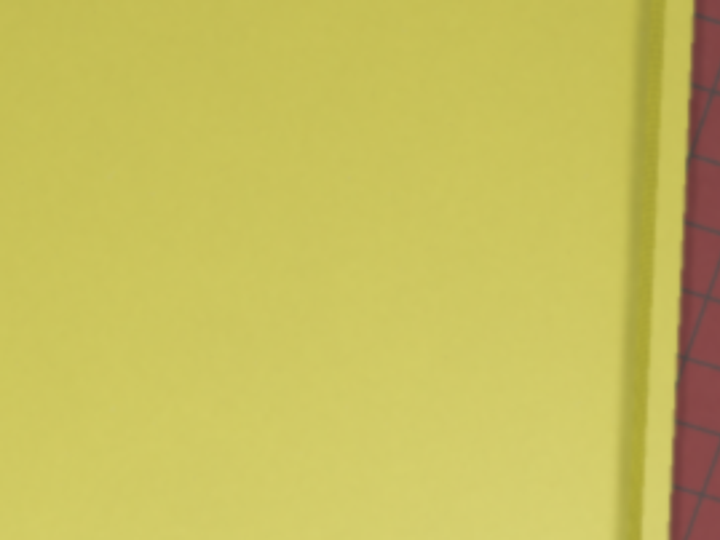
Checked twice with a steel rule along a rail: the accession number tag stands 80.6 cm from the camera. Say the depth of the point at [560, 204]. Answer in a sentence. It's about 27.9 cm away.
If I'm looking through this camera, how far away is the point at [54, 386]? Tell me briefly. Maybe 27.4 cm.
